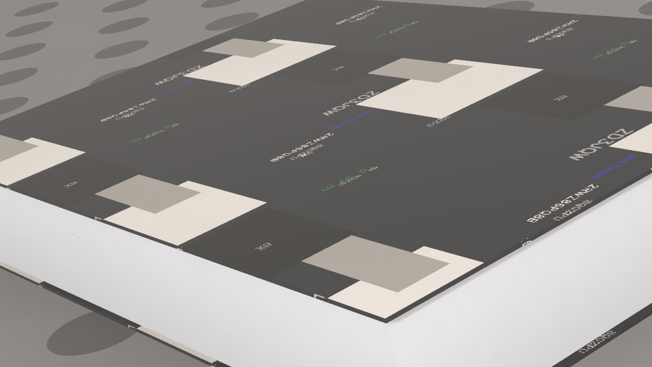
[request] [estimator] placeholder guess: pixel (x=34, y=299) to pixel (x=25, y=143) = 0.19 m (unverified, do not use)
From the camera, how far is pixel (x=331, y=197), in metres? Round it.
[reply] It's about 0.31 m away.
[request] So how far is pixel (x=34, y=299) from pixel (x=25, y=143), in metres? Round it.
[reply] My estimate is 0.05 m.
